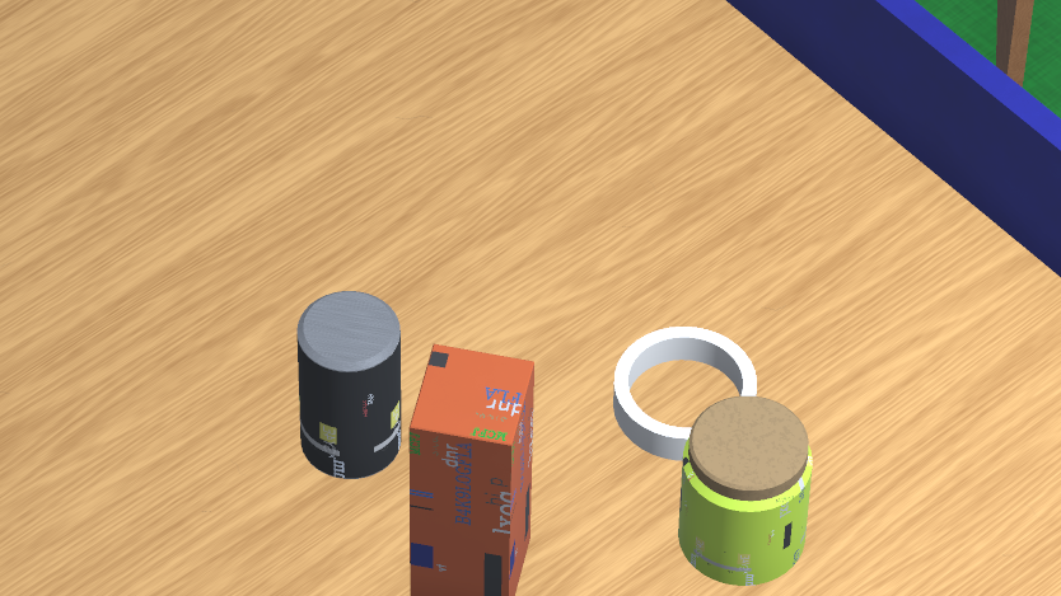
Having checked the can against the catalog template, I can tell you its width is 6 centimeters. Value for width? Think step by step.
Real size: about 6.0 cm (as stated)
So the width is 6.0 cm.
